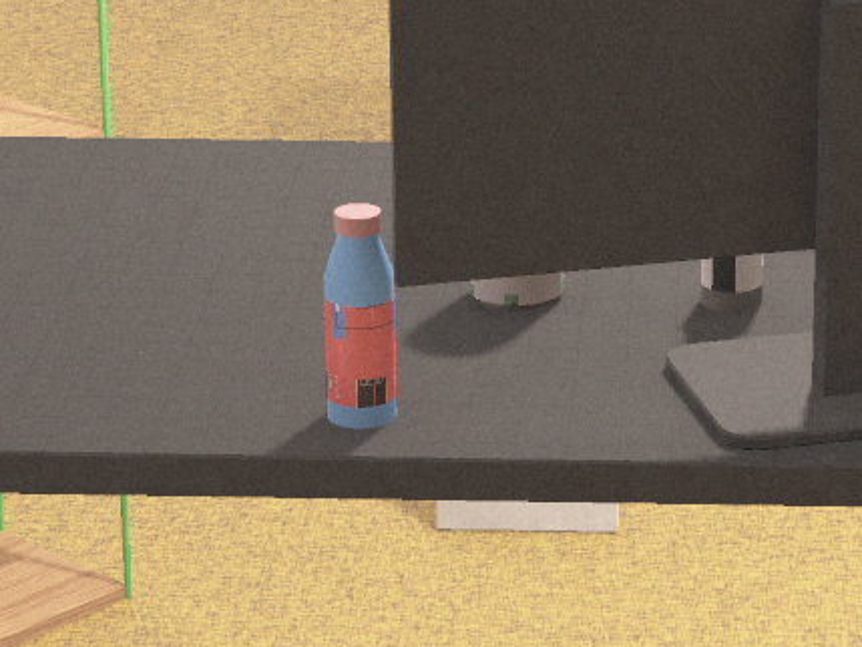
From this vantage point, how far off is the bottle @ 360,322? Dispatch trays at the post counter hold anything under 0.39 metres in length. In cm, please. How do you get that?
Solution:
Real size ≈ 14.8 cm
Opposite edges: (357, 203), (362, 426)
Size in the image = sqrt((362 - 357)^2 + (426 - 203)^2) = 223 px
Focal length ≈ 3590 px
Distance from the camera = focal length * real size / size in the image = 3590 * 14.8 / 223 = 238.3 cm
